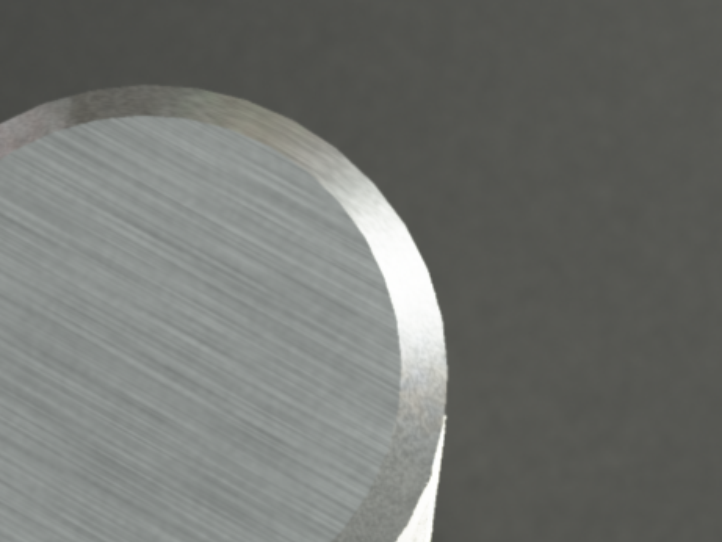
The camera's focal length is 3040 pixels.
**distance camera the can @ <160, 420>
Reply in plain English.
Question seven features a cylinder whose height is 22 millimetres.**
Approximately 261 millimetres.

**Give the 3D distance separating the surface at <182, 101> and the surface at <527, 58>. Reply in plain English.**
Close to 144 millimetres.

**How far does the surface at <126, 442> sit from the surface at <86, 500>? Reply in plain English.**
roughly 6 millimetres

